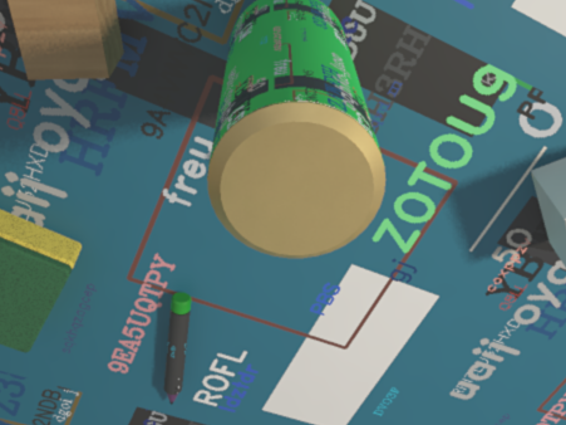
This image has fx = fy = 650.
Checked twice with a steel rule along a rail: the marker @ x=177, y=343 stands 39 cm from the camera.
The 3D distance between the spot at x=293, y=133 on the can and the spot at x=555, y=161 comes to 21 cm.
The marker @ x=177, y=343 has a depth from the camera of 39 cm.
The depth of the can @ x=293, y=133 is 18 cm.
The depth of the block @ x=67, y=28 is 27 cm.
